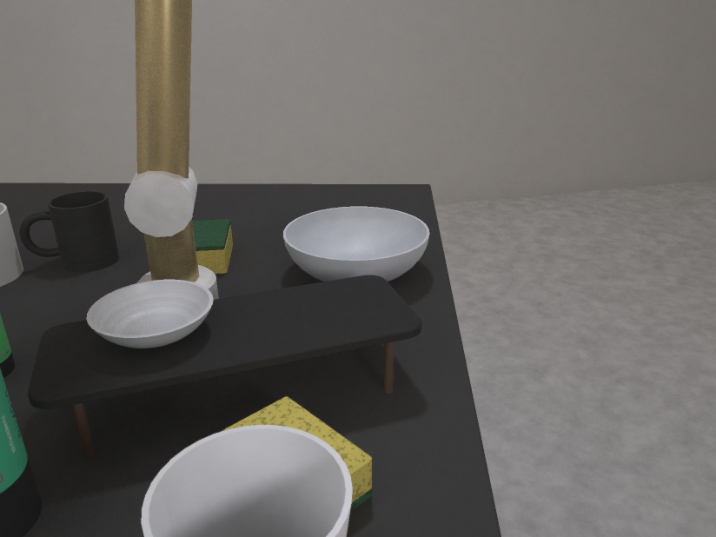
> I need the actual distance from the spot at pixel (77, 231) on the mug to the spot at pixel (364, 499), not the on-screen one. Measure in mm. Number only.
491
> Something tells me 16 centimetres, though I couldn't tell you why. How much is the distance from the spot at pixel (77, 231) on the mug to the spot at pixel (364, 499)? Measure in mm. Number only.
491
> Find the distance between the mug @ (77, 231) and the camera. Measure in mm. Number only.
706
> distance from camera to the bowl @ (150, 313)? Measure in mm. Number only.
499
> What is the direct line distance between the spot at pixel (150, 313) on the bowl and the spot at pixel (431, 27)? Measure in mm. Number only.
2663
